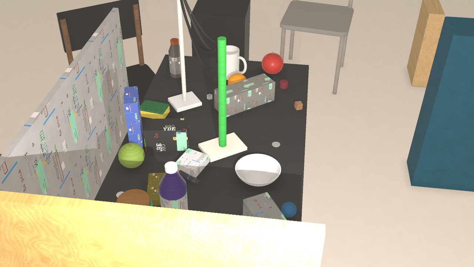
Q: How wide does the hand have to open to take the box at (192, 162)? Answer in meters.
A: Approx. 0.08 m
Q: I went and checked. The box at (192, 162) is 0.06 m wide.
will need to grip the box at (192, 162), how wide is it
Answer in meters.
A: 0.06 m
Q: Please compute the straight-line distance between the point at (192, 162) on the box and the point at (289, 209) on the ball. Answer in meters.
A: Approx. 0.25 m
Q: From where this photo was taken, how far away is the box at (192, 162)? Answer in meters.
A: Approx. 1.2 m
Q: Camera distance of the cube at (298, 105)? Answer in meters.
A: Approx. 1.4 m
